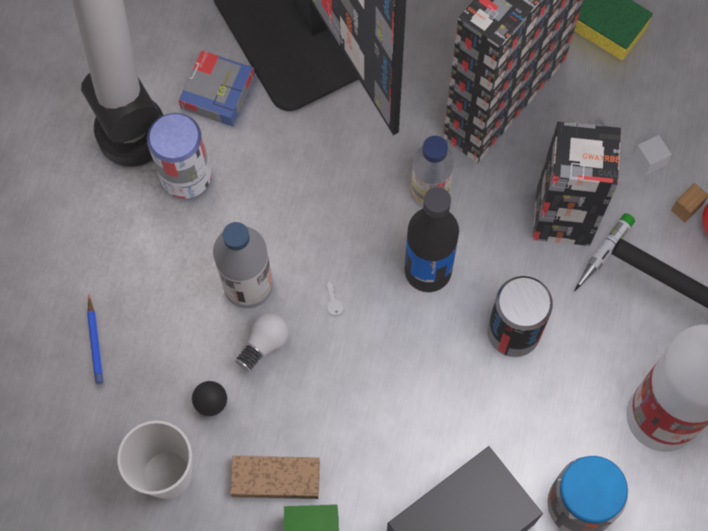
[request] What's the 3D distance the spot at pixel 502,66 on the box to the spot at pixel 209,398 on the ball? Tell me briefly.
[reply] Roughly 0.52 metres.
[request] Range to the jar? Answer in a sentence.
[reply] Its depth is about 1.5 metres.
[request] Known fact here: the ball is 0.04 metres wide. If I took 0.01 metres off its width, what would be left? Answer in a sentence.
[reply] It works out to 0.03 metres.
